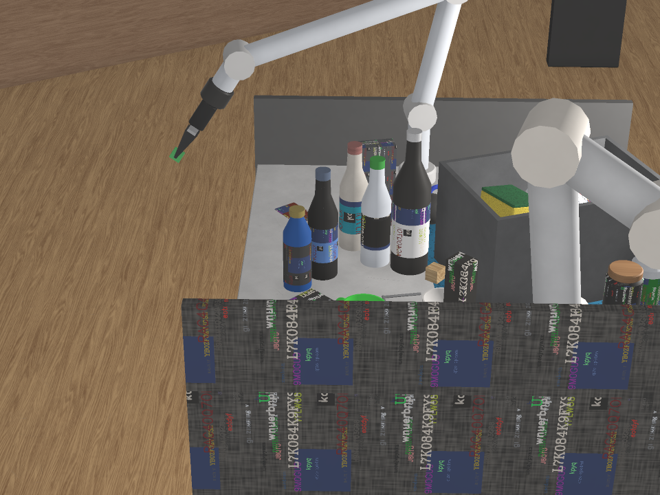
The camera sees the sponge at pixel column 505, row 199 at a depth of 2.45 m.
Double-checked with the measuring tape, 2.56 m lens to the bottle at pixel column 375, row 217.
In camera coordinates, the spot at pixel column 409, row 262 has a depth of 2.58 m.
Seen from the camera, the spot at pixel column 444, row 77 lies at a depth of 5.7 m.
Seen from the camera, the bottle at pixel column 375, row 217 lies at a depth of 2.56 m.
